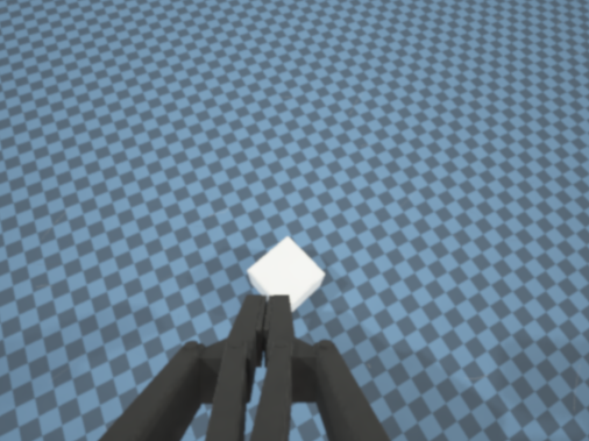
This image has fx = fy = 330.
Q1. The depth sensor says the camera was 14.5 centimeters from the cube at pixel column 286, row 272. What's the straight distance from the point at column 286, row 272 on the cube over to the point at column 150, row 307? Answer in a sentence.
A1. The segment joining the point at column 286, row 272 on the cube and the point at column 150, row 307 has a length of 7 centimeters.

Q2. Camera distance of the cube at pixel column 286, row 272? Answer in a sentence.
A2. The cube at pixel column 286, row 272 is at a depth of 14.5 centimeters.

